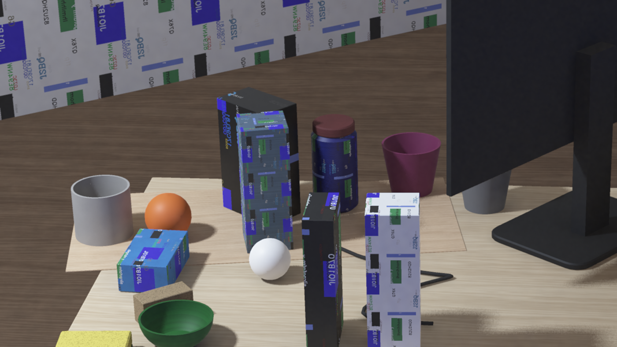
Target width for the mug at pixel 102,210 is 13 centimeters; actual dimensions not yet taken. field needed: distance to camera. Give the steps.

Actual span: about 8.3 cm
Edge pixels: (73, 213), (131, 208)
Span in the image = sqrt((131 - 73)^2 + (213 - 208)^2) = 58 px
Focal length: about 1700 px
Depth = focal length * actual span / span in the image = 1700 * 8.3 / 58 = 243.3 cm
